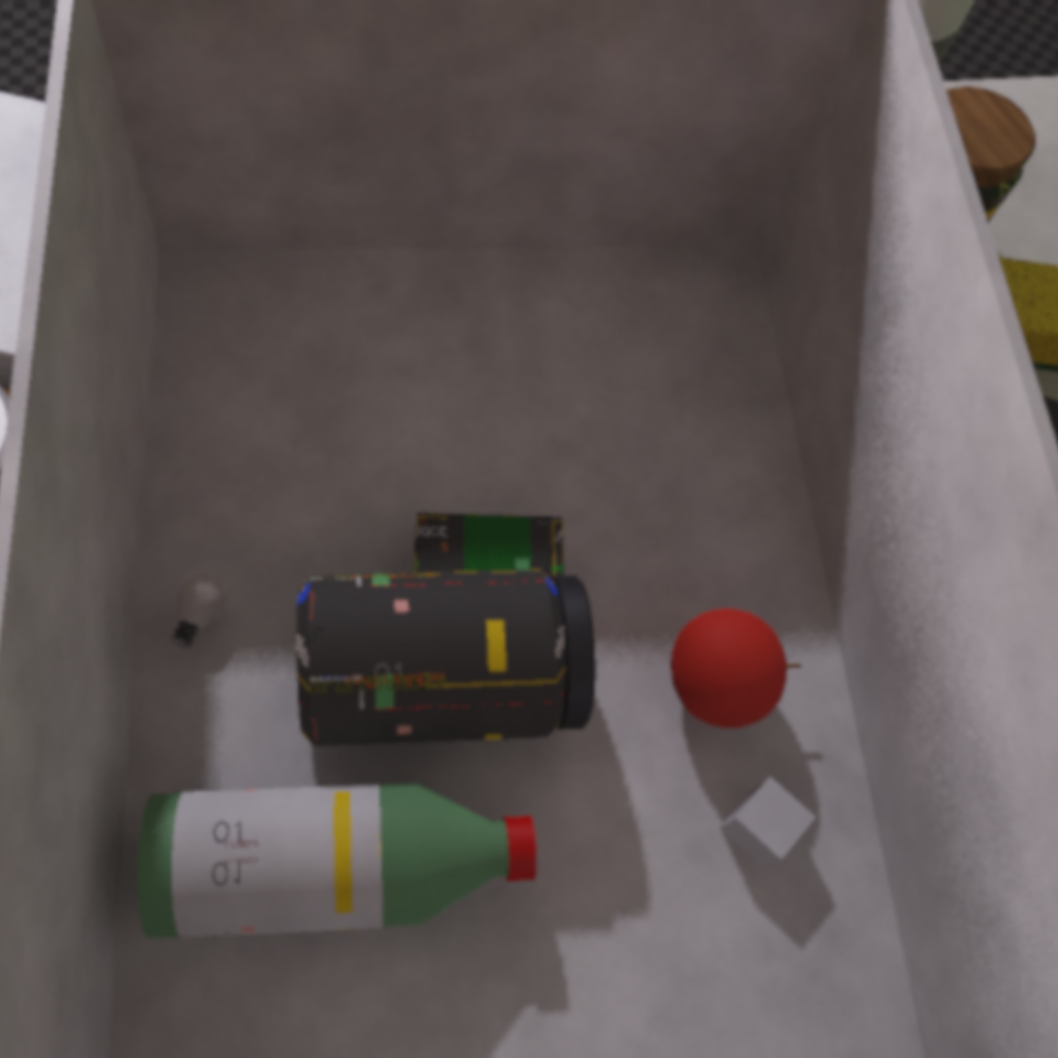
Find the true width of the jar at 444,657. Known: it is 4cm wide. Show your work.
Actual size ≈ 4.0 cm (your figure)
So the width is 4.0 cm.
